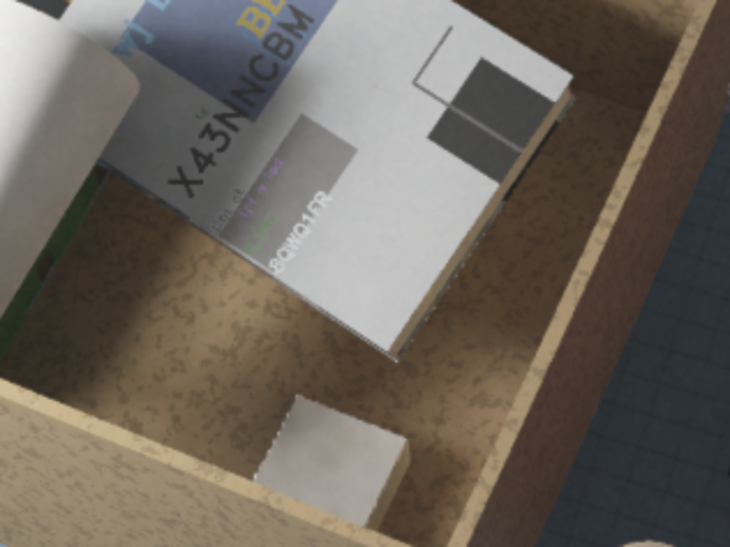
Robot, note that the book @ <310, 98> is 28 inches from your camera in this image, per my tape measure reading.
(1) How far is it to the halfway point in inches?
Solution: Going by the figure you gave, it's 14 inches.
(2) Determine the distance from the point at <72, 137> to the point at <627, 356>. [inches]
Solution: 9.2 inches
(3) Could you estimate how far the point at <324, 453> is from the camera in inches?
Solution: 29.2 inches from the camera.
